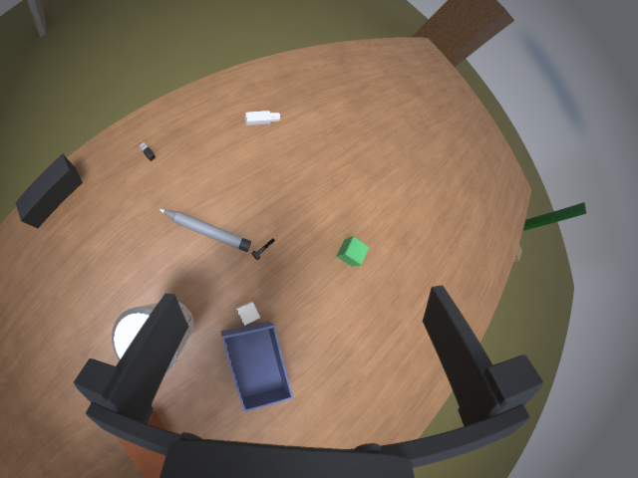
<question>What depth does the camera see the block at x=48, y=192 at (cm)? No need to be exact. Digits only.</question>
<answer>18</answer>
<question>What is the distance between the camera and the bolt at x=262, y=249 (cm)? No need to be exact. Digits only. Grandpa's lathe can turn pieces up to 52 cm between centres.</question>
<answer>31</answer>
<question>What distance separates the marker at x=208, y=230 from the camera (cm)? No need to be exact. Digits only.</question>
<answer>28</answer>
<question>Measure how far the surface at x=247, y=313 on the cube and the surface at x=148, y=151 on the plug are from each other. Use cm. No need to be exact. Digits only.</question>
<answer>25</answer>
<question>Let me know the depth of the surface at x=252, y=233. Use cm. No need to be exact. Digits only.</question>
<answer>31</answer>
